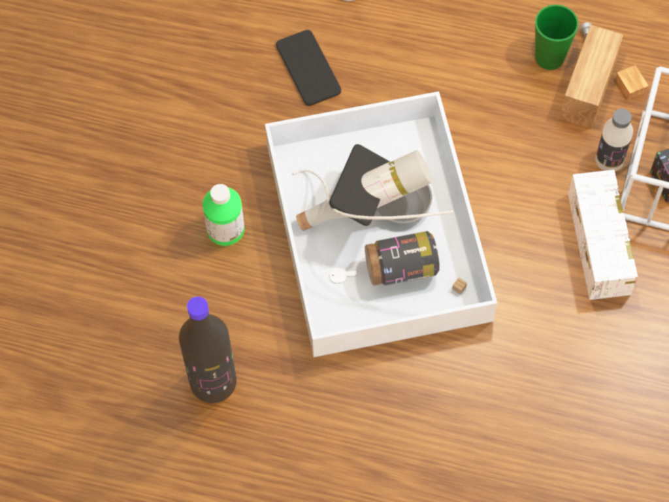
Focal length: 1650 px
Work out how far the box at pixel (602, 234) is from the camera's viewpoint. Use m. 2.68
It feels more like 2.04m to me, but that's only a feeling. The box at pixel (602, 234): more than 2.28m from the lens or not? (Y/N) Y
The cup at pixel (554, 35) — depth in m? 2.9
